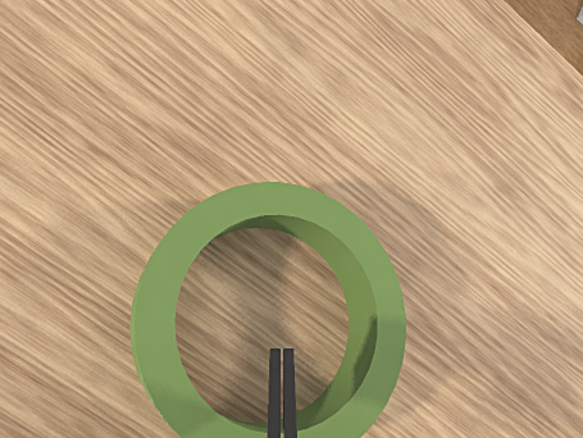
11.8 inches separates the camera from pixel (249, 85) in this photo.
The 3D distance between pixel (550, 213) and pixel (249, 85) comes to 9.3 inches.
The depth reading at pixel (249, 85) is 11.8 inches.
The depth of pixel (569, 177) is 15 inches.
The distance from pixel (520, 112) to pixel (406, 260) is 6.2 inches.
